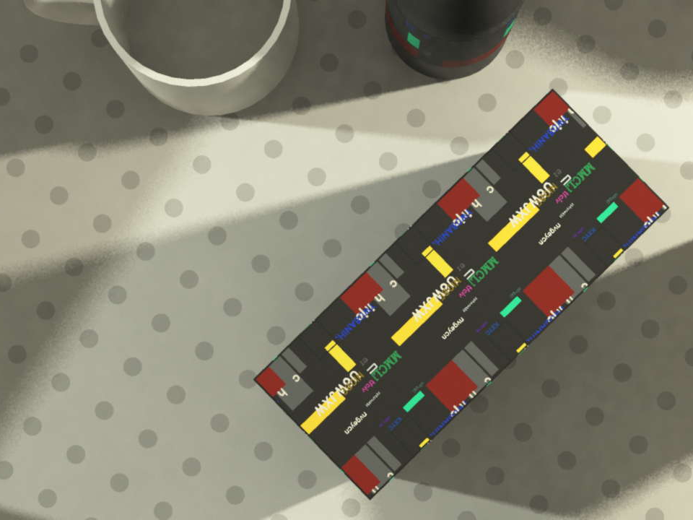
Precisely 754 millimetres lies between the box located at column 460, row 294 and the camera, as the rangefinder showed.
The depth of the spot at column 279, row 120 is 956 millimetres.
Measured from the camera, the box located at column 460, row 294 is 754 millimetres away.
